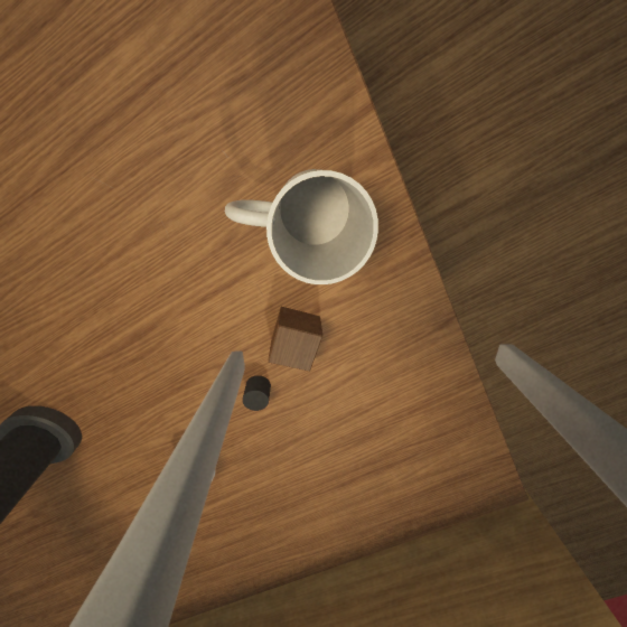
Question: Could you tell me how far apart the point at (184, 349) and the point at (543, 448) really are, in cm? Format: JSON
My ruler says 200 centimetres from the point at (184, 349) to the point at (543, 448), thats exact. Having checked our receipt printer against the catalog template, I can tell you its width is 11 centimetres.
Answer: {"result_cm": 200}

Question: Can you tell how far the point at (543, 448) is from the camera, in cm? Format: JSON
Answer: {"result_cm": 159.7}

